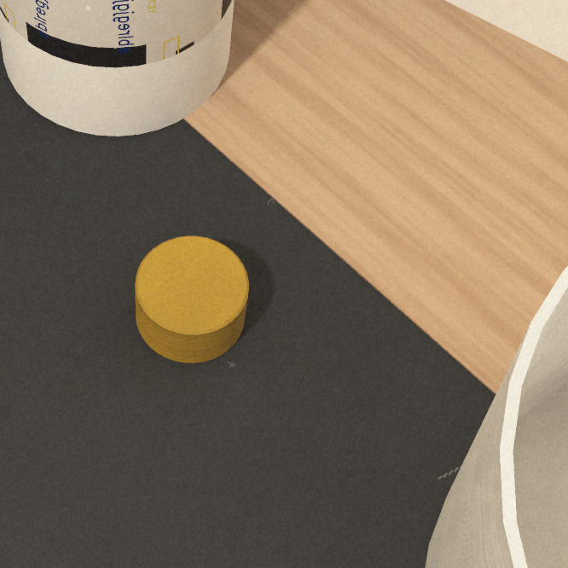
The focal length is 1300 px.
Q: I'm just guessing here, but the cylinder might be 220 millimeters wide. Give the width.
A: 36 millimeters
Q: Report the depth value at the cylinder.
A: 422 millimeters
